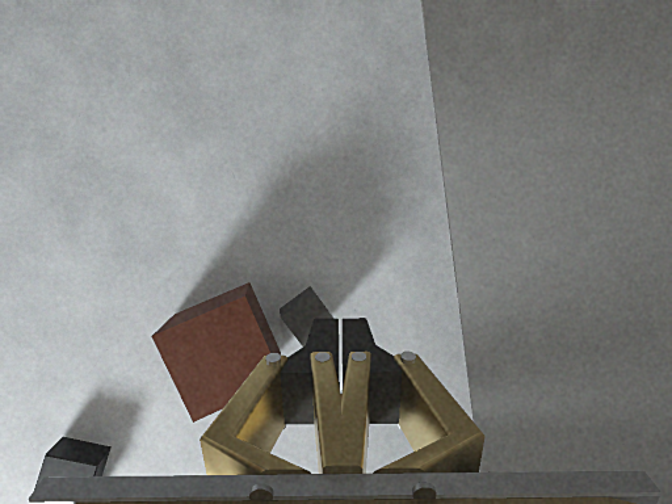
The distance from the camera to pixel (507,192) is 117 cm.
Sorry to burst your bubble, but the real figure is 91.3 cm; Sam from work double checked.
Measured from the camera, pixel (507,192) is 91.3 cm away.
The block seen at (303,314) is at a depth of 21 cm.
